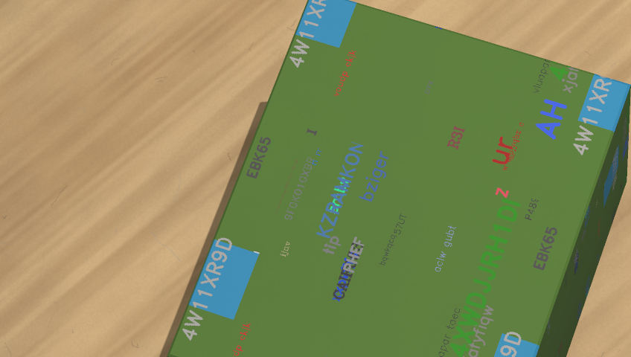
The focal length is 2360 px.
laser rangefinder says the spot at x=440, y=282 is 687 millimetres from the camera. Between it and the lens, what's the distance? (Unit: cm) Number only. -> 68.7
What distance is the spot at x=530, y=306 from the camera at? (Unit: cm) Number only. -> 68.2
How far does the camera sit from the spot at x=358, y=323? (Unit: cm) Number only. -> 68.6
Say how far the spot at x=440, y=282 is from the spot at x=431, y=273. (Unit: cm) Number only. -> 0.4
